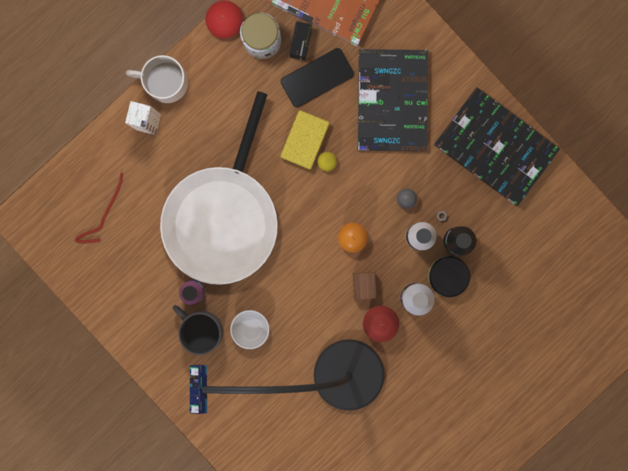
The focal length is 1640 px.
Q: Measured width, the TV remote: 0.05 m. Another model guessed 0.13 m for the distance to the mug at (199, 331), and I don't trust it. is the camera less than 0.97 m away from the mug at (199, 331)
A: no
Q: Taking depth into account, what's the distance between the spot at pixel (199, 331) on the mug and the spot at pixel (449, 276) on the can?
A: around 0.53 m
